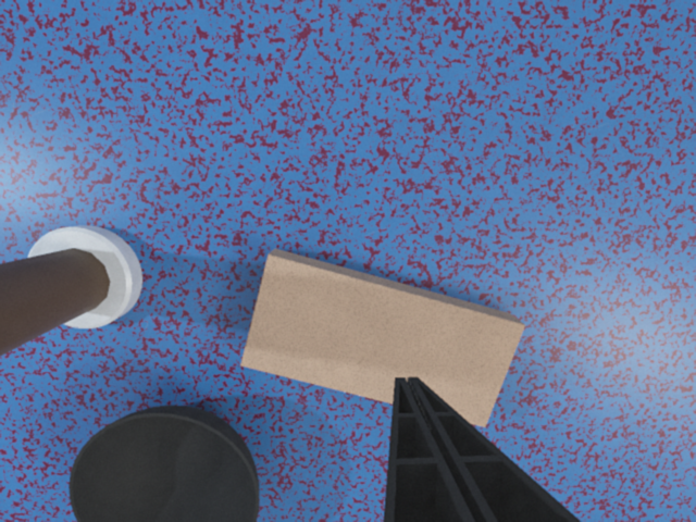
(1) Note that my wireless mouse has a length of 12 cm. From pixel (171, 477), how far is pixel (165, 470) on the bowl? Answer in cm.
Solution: 1
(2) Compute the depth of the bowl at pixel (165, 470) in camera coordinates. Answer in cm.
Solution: 36.6
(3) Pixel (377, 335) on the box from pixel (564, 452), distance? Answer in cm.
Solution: 24.5
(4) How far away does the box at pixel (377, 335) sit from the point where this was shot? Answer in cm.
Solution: 31.2
